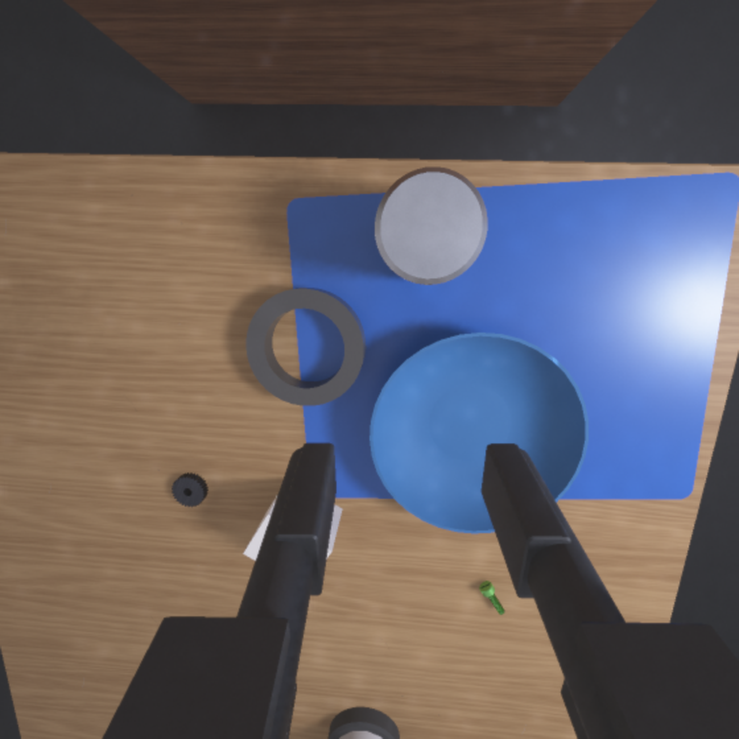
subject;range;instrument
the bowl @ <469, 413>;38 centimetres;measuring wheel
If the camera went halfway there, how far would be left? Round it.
19 centimetres
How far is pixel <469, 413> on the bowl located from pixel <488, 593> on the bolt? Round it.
19 centimetres
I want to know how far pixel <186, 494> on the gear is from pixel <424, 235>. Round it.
35 centimetres
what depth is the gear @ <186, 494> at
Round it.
42 centimetres
